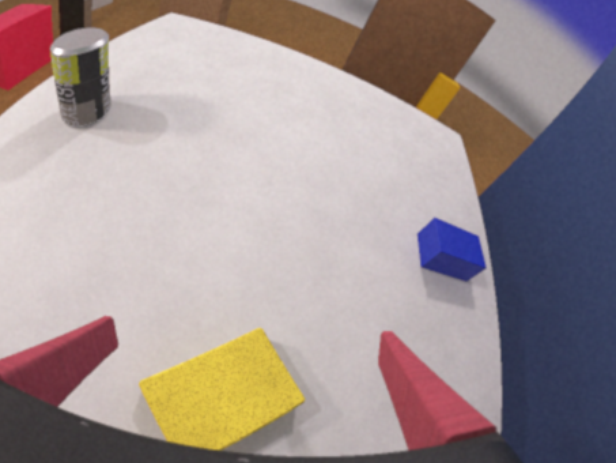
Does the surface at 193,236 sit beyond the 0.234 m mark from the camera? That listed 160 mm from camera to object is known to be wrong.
Yep.

